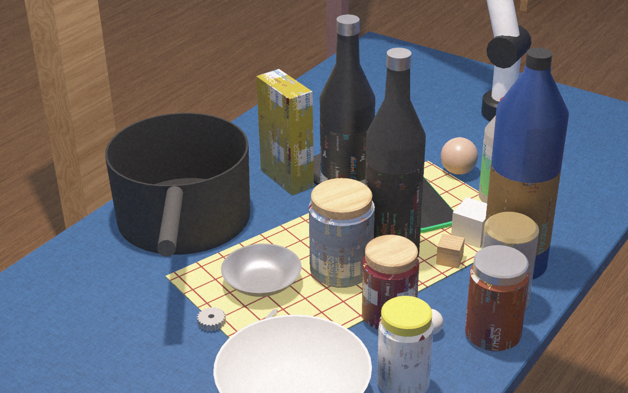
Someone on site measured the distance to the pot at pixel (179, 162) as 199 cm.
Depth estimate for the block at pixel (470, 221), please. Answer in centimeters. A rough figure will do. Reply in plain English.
Depth: 179 cm.
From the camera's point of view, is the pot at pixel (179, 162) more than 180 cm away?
yes
